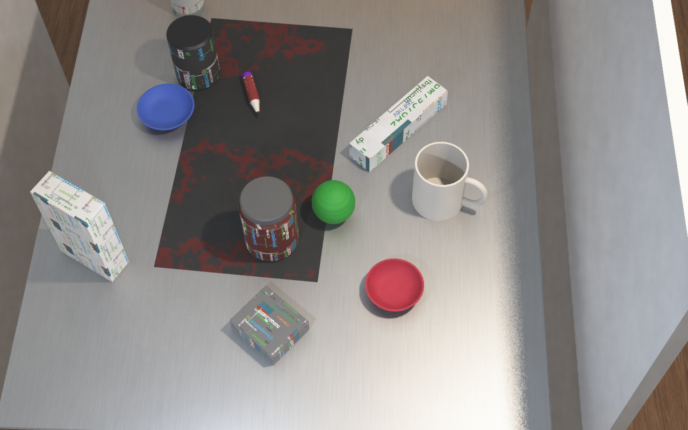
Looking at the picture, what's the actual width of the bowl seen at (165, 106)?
0.09 m
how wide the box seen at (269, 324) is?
0.09 m
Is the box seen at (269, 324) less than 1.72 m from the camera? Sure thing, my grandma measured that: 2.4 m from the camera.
no
